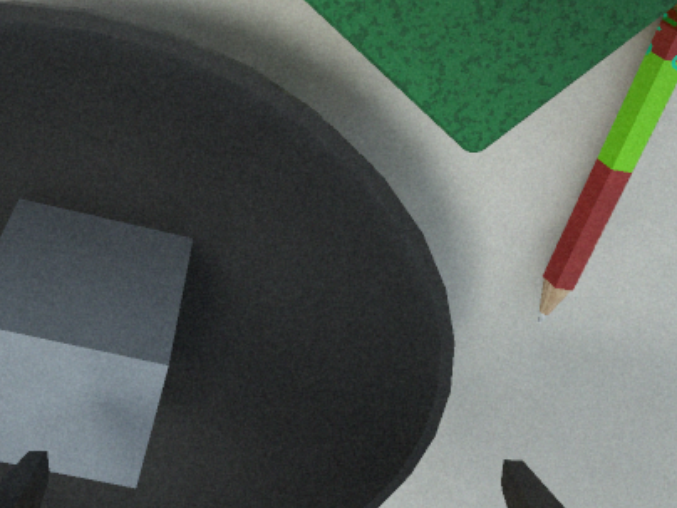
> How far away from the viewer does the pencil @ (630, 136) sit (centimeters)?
approximately 19.5 centimeters
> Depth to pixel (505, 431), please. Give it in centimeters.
approximately 27 centimeters
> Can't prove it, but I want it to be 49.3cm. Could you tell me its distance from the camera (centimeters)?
approximately 27 centimeters
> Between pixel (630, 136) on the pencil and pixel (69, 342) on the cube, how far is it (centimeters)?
approximately 13.1 centimeters
